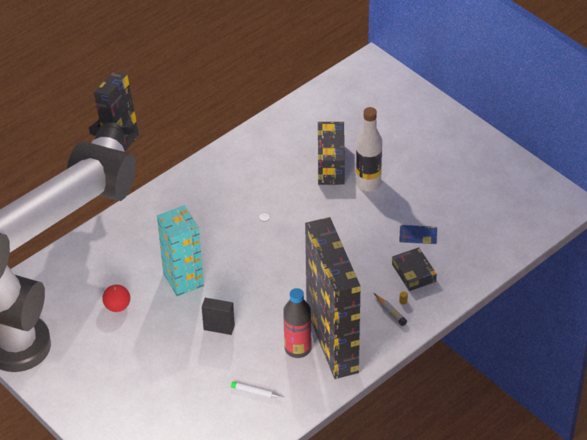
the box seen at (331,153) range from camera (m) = 3.97
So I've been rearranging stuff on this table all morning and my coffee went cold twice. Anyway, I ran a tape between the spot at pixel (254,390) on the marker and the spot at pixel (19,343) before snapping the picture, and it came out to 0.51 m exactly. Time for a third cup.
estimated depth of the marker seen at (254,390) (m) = 3.58
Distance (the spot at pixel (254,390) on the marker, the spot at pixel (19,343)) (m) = 0.51
